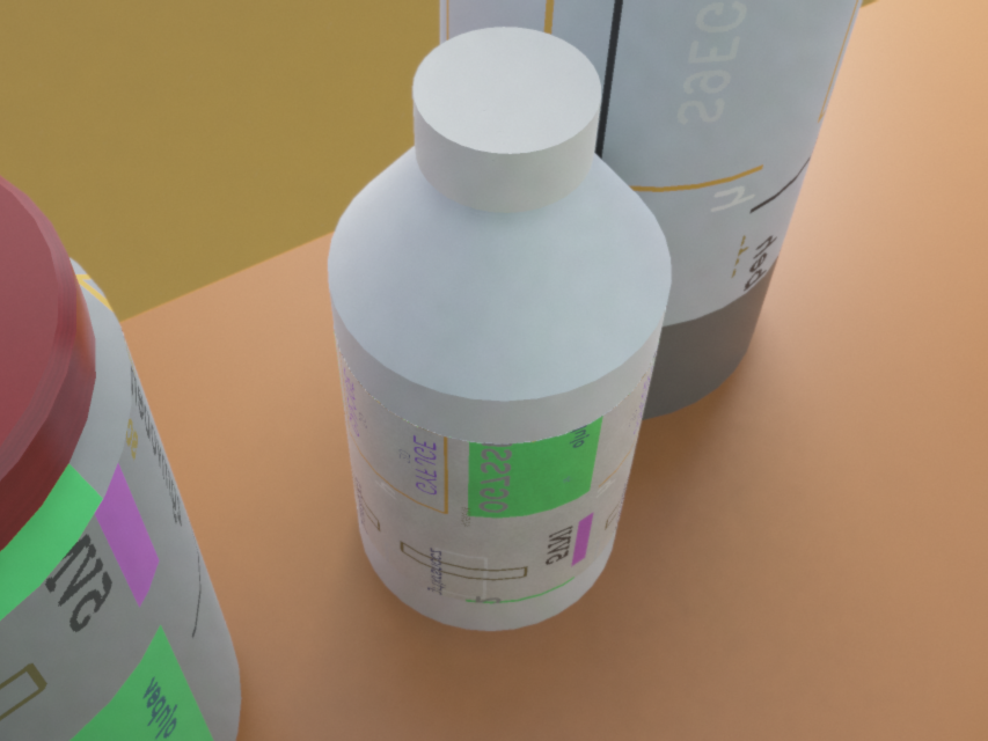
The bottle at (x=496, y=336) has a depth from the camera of 8.1 inches.
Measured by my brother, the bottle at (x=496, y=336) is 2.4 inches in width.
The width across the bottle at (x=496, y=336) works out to 2.4 inches.
